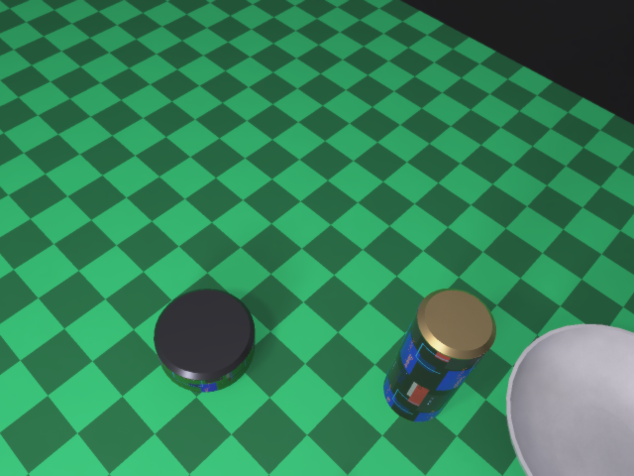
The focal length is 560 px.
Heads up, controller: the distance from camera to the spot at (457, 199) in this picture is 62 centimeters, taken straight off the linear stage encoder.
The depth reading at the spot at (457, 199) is 62 centimeters.
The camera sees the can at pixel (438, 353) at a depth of 37 centimeters.
